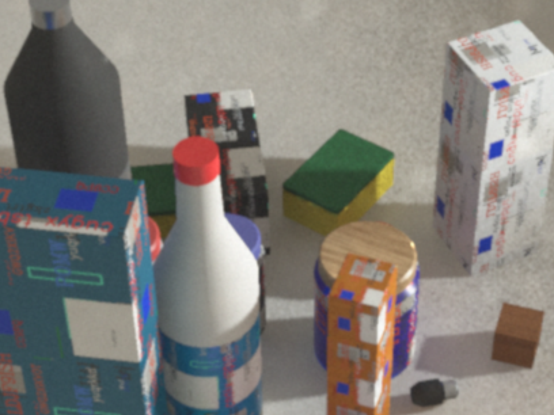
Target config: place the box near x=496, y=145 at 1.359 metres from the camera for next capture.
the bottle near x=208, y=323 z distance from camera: 1.057 metres
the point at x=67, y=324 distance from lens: 0.989 metres
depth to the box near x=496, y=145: 1.225 metres
